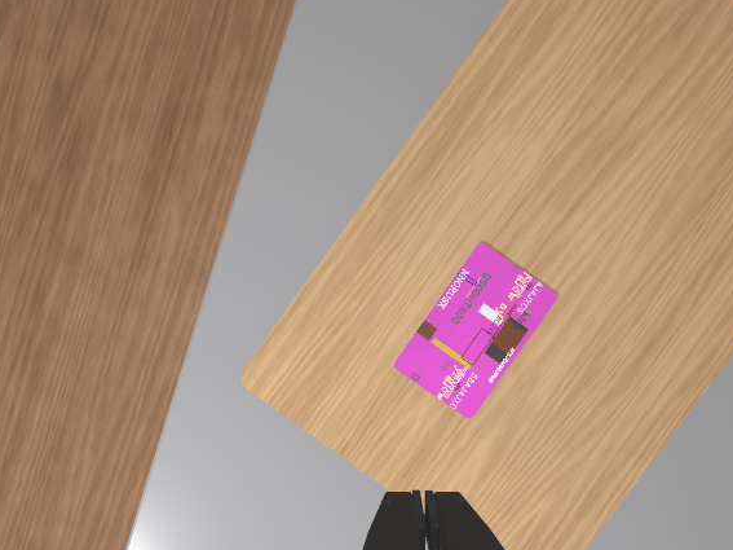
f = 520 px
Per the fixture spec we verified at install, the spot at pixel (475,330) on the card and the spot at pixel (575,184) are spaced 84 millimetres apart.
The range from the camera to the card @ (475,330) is 248 millimetres.
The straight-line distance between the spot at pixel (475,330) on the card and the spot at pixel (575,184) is 84 millimetres.
